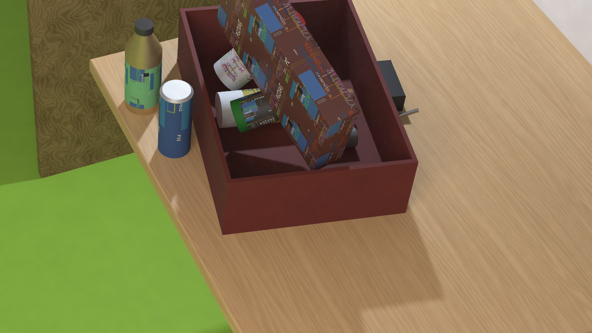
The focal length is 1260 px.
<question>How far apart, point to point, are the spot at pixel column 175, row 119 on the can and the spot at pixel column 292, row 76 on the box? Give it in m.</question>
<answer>About 0.24 m</answer>
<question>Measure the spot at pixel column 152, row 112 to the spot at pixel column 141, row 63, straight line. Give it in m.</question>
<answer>About 0.12 m</answer>
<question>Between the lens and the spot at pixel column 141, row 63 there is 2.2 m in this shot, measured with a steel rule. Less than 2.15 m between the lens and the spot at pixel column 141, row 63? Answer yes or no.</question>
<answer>No</answer>
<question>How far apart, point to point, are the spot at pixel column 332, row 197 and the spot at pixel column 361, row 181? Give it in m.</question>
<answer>About 0.06 m</answer>
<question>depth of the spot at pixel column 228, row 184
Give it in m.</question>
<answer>About 2.03 m</answer>
